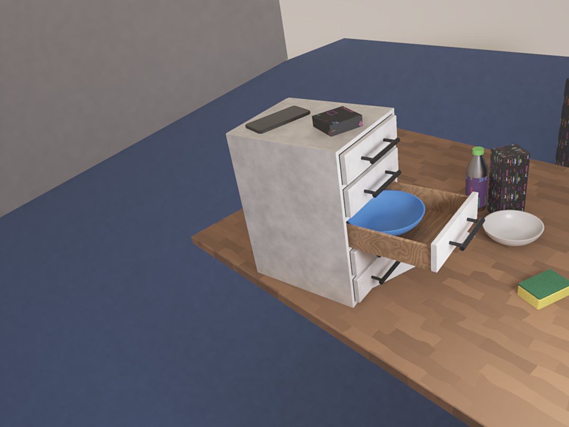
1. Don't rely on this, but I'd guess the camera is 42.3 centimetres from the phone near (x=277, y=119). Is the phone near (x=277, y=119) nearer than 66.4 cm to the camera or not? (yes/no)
no
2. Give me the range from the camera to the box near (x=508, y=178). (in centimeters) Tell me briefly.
About 135.2 cm from the camera.
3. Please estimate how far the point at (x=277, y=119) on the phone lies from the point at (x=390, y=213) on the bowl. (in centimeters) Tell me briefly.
Approximately 35.1 cm.
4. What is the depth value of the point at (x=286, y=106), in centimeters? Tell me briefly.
About 128.7 cm from the camera.
